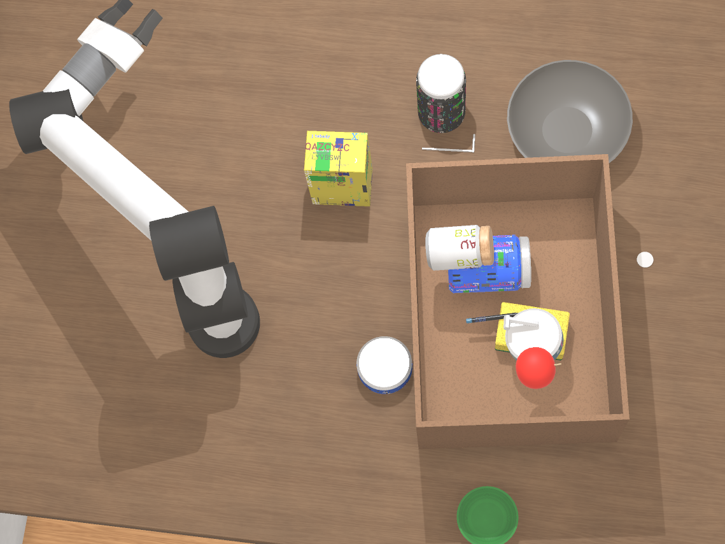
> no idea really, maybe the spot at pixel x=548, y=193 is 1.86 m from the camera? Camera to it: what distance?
2.38 m
